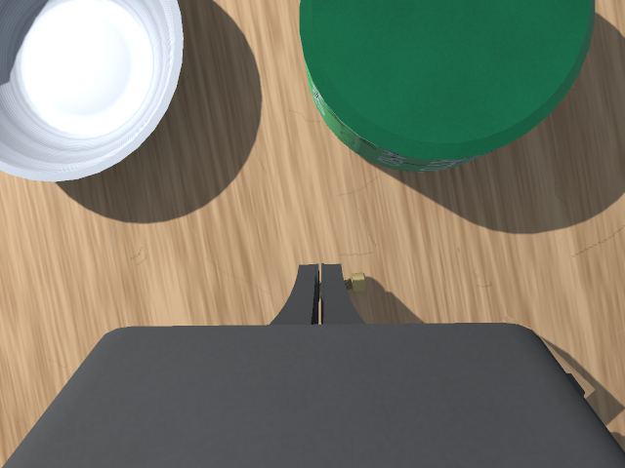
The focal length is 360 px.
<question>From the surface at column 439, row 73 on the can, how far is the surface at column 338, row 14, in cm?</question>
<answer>3.4 cm</answer>
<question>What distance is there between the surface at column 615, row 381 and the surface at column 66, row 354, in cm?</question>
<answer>21.5 cm</answer>
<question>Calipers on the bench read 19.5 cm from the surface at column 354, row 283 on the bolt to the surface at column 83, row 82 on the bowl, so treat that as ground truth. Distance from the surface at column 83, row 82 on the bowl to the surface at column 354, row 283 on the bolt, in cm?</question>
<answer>19.5 cm</answer>
